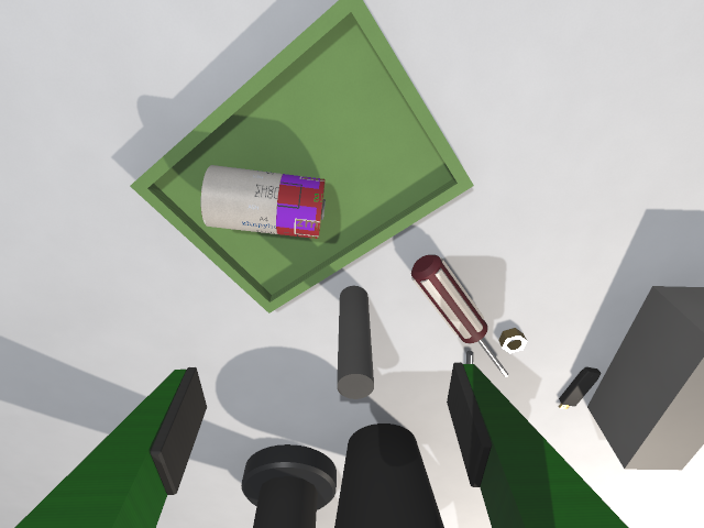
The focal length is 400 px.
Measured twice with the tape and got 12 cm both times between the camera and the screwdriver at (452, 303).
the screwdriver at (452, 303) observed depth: 12 cm
